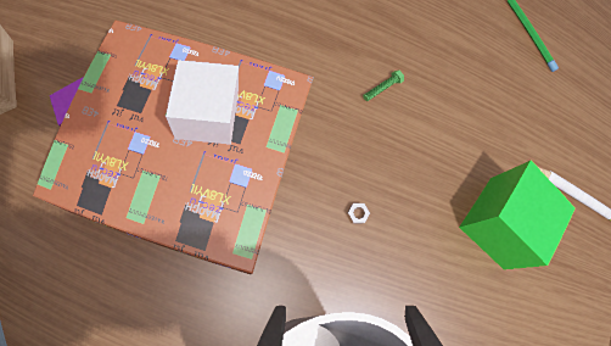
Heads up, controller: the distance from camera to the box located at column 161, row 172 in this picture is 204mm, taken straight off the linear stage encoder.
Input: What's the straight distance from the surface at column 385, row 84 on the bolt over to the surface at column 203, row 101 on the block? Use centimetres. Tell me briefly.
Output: I get 15.6 centimetres.
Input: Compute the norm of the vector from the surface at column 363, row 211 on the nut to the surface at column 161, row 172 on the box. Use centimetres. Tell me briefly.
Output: I get 13.4 centimetres.
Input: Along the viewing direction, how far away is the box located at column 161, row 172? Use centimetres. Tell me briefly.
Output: That's given as 20.4 centimetres.
